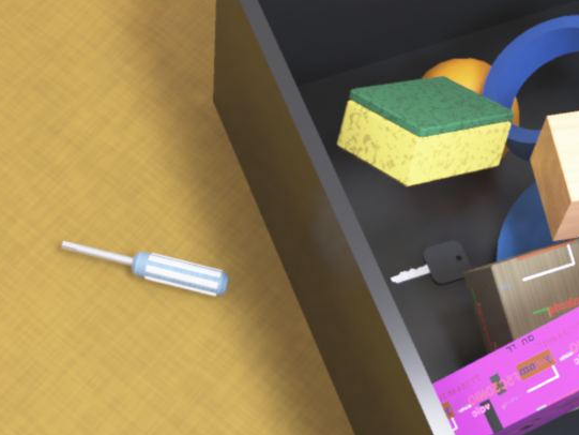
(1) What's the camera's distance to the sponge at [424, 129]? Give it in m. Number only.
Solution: 0.827
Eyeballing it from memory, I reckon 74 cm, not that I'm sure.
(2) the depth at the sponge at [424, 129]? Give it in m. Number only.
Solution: 0.827
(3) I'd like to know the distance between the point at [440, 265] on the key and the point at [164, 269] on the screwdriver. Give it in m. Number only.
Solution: 0.178
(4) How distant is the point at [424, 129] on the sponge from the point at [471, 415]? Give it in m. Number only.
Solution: 0.162
